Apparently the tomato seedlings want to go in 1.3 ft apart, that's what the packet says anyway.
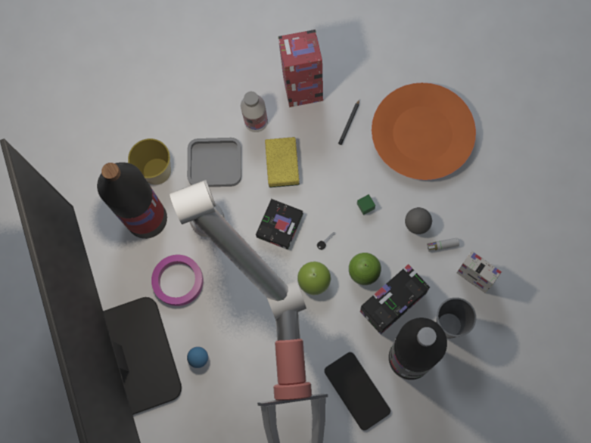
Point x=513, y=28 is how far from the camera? about 6.2 ft
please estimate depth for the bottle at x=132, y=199 about 5.1 ft
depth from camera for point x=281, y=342 about 4.9 ft
